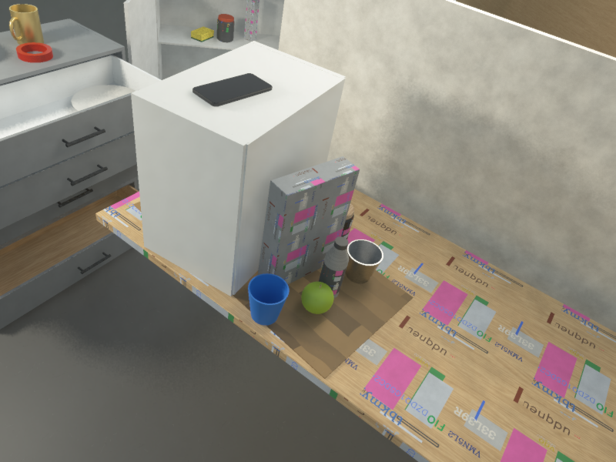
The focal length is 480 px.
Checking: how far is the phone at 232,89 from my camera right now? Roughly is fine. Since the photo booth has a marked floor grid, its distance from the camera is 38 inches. The answer is 38 inches.
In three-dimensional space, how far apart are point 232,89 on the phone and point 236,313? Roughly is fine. It comes to 19 inches.
